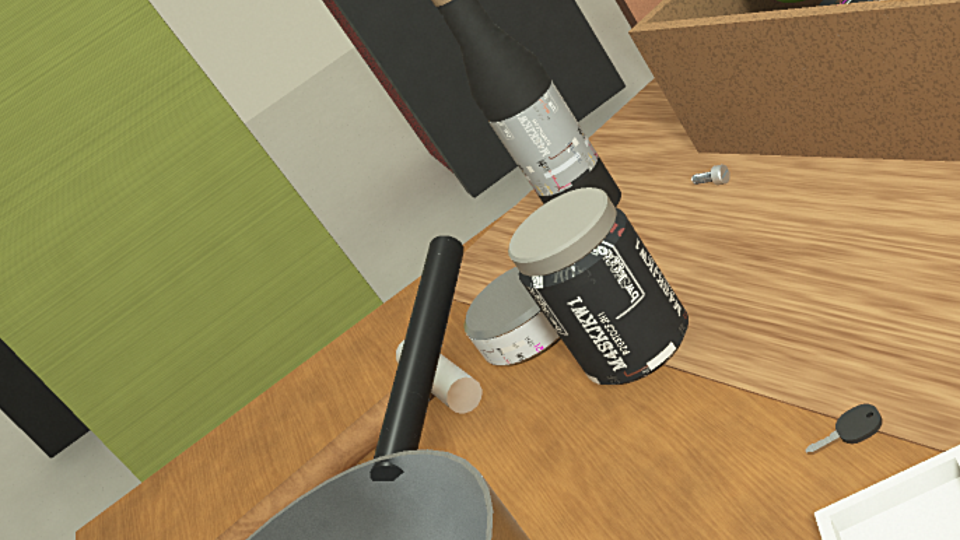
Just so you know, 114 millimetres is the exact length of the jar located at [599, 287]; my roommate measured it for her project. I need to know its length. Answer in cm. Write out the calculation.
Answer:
True span = 11.4 cm (from the question)
There's nothing to calculate: the length is 11.4 cm.
